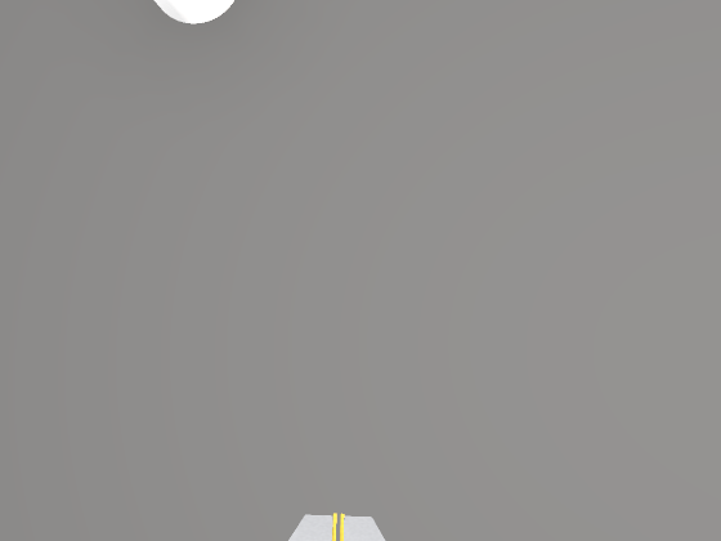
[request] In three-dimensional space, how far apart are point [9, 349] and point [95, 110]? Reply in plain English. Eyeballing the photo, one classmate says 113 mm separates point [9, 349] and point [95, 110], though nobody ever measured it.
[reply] That's roughly 83 mm.
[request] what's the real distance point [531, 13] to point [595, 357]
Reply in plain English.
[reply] approx 108 mm
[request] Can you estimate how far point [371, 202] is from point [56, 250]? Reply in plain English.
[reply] Somewhere around 104 mm.
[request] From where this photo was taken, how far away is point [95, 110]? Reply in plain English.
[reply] I'd say 219 mm.
